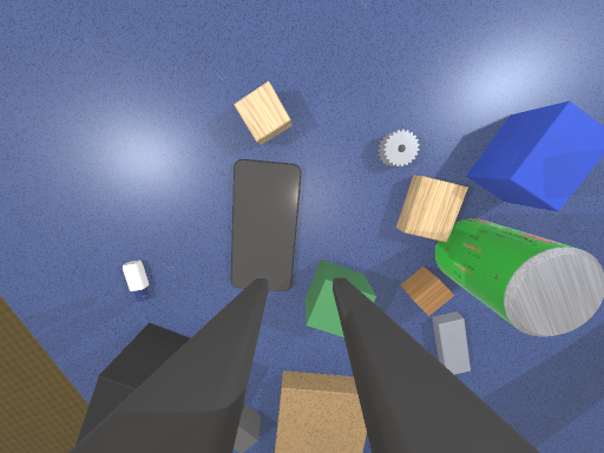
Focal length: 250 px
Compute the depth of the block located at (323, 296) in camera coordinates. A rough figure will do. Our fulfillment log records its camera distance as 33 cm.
The stated value is 33 cm.
